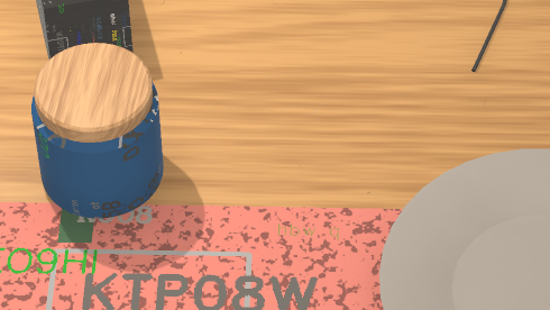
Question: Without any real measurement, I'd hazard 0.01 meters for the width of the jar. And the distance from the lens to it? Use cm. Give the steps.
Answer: Physical span ≈ 8.3 cm
Endpoints: (35, 135), (159, 125)
Apparent span = √((159 − 35)² + (135 − 125)²) = 124 px
Focal length ≈ 2010 px
Depth = focal length × physical span ÷ apparent span = 2010 × 8.3 ÷ 124 = 134.5 cm
